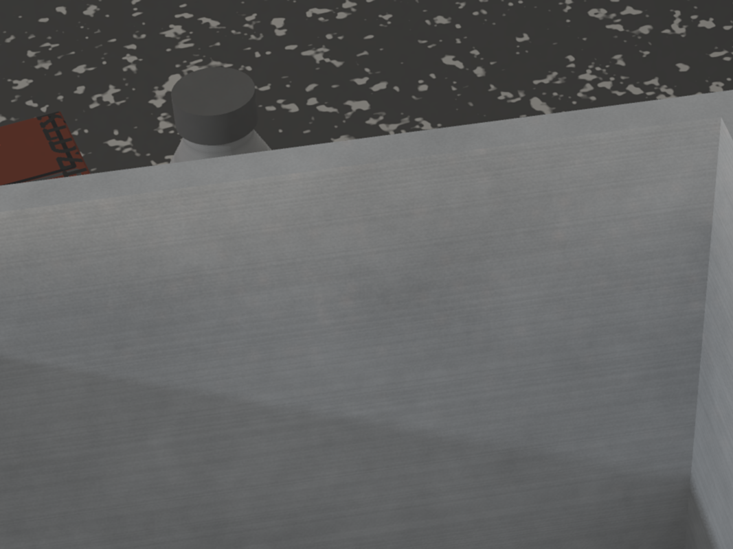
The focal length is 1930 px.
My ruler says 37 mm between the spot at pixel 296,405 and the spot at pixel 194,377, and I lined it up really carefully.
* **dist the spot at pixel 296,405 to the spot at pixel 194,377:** 37 mm.
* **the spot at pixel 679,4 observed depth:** 1008 mm.
